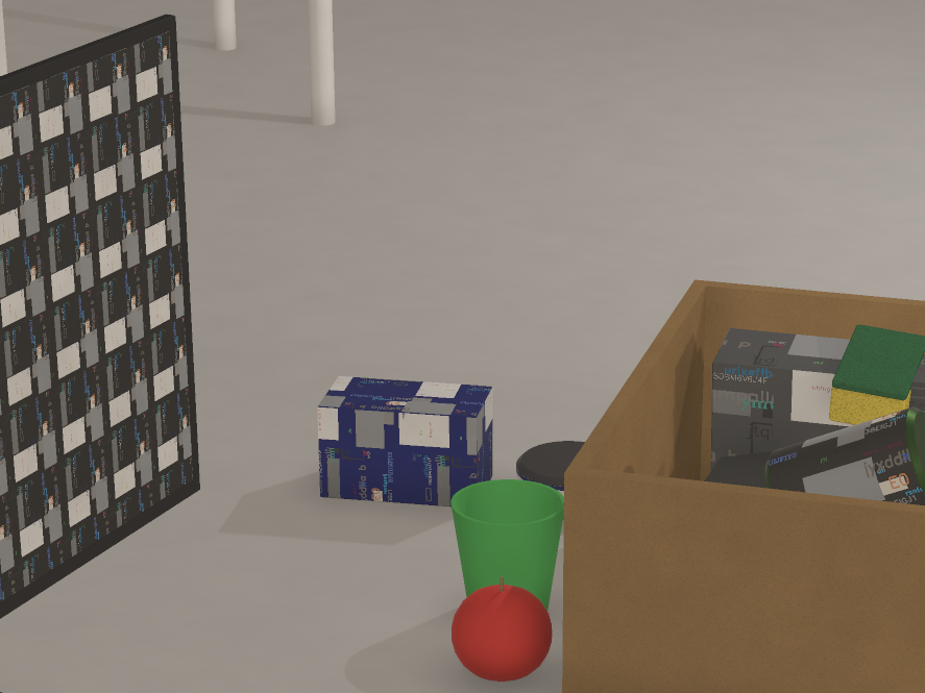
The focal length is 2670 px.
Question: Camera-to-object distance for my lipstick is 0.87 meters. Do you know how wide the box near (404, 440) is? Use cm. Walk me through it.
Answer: Distance from the camera ≈ 211.4 cm
Edge pixels: (318, 436), (492, 447)
Size in the image = √((492 - 318)² + (447 - 436)²) = 174 px
Actual size = distance from the camera · size in the image / focal length = 211.4 · 174 / 2670 = 13.8 cm
